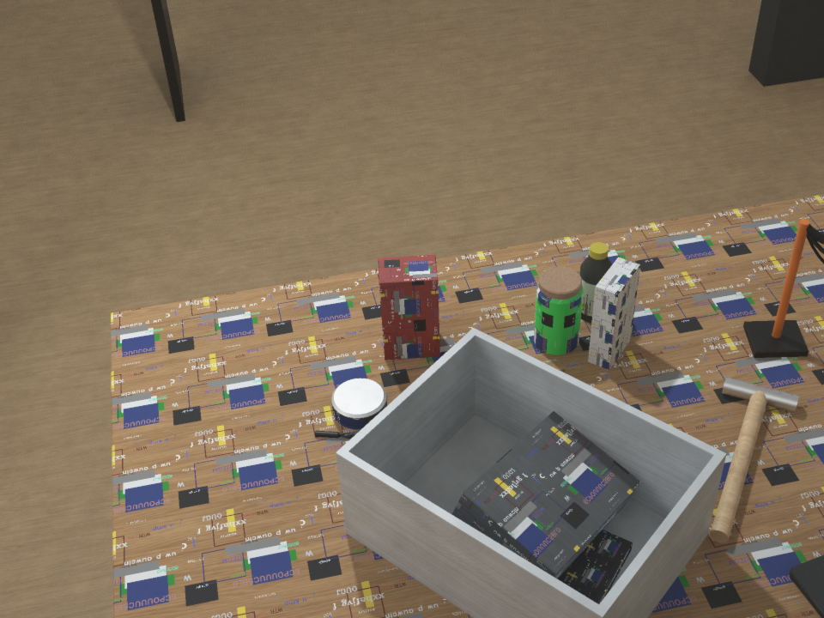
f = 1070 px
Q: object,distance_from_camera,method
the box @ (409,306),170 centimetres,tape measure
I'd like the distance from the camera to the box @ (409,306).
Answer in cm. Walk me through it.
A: Distance ≈ 170.0 cm (your figure)
So the depth is 170.0 cm.
